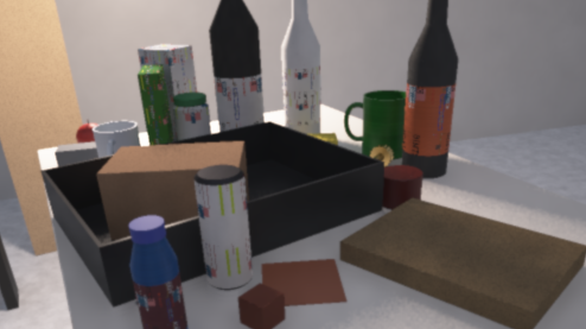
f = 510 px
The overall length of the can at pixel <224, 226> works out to 5 inches.
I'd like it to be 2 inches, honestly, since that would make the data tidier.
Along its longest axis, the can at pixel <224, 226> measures 5 inches.
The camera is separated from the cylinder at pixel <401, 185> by 29 inches.
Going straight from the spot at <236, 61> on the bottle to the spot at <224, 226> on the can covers 18 inches.
